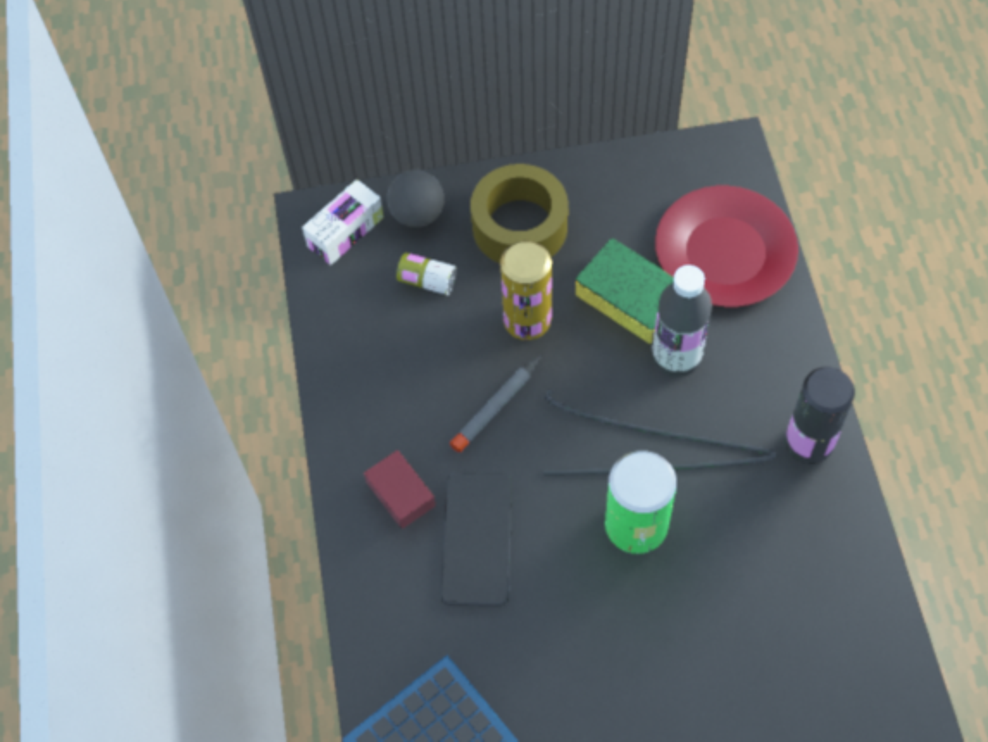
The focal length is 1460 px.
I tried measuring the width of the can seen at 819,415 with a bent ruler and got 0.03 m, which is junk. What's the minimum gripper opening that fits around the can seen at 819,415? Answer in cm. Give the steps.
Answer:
Depth ≈ 149.3 cm
Endpoints: (795, 407), (842, 423)
Size in the image = √((842 − 795)² + (423 − 407)²) = 50 px
True size = depth × size in the image / focal length = 149.3 × 50 / 1460 = 5.1 cm
